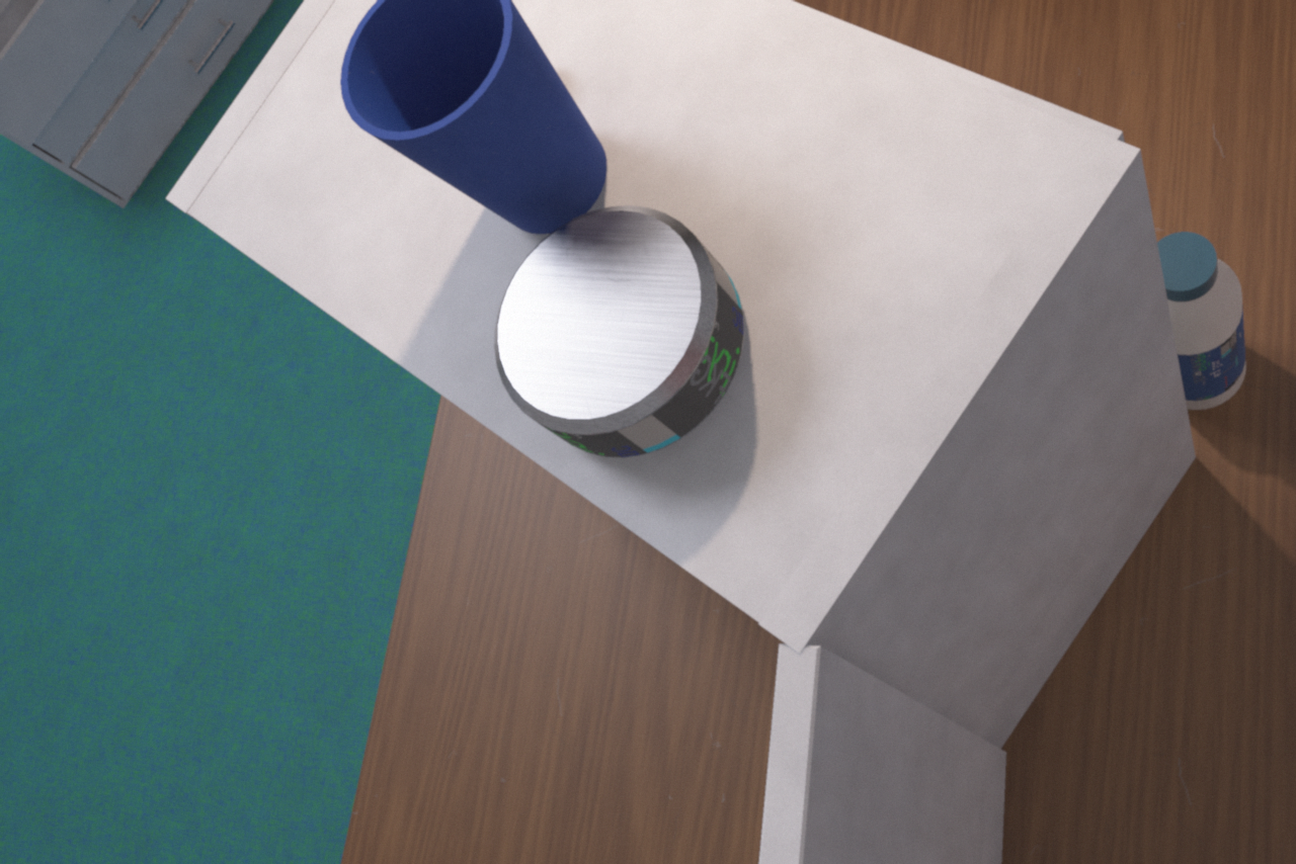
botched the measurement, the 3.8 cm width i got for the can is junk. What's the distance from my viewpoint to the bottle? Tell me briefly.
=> Maybe 63.1 cm.
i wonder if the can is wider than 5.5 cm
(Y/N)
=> Y
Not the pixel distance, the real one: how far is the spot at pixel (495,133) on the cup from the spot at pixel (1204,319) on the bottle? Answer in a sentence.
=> It comes to 36.9 cm.
